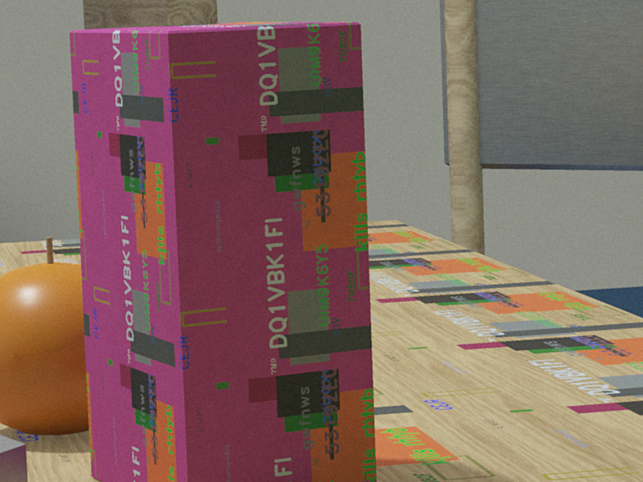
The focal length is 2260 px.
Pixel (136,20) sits 255.5 cm from the camera.
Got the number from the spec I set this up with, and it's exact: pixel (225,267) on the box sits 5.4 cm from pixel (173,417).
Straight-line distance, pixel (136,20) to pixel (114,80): 195.6 cm.
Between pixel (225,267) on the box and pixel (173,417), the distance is 5.4 cm.
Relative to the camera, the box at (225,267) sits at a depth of 74.9 cm.
